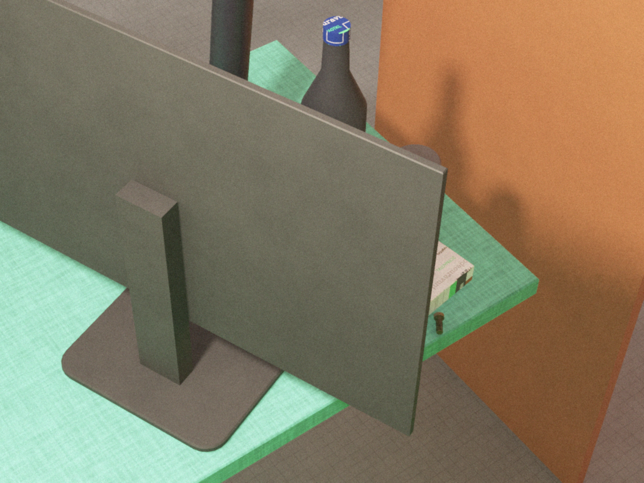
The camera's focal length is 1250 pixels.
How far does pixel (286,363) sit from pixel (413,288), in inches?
9.5 inches
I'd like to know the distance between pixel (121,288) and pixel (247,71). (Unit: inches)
11.7 inches
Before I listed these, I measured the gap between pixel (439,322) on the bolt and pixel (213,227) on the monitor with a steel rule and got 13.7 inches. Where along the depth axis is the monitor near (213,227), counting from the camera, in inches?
44.3 inches
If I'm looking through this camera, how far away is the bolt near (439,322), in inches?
53.9 inches
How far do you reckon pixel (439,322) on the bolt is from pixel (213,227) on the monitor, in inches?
13.7 inches
